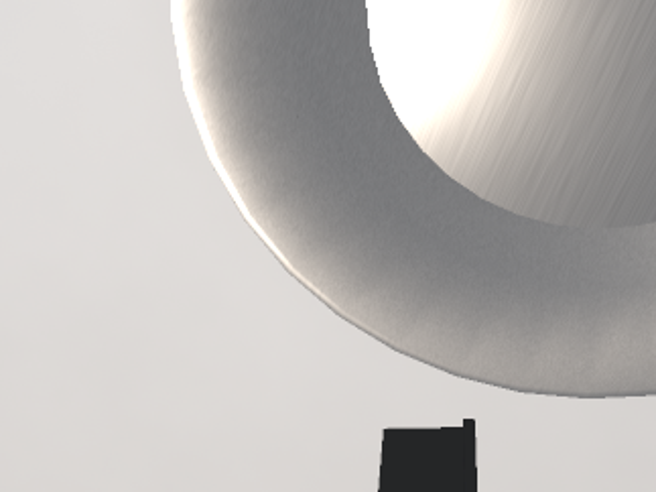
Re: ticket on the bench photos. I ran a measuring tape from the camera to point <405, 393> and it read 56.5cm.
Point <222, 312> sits 55.2cm from the camera.
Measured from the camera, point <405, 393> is 56.5cm away.
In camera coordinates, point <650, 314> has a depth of 50.9cm.
